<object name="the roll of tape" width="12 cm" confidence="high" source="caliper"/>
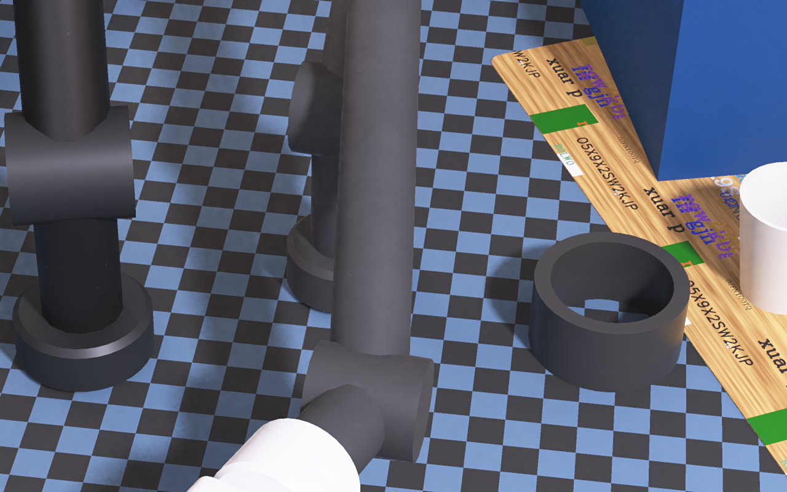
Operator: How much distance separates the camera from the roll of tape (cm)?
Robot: 160
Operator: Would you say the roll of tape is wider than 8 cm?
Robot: Yes
